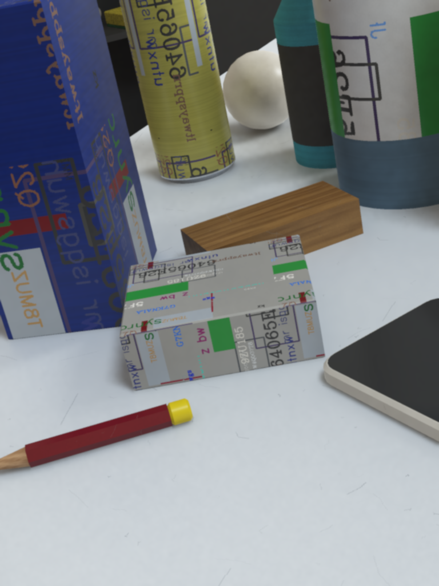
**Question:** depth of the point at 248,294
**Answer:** 401 millimeters, roughly.

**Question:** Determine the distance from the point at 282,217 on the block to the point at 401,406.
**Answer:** About 172 millimeters apart.

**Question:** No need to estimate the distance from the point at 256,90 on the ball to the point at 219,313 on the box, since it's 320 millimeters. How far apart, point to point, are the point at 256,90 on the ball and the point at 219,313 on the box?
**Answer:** Straight line: 320 millimeters.

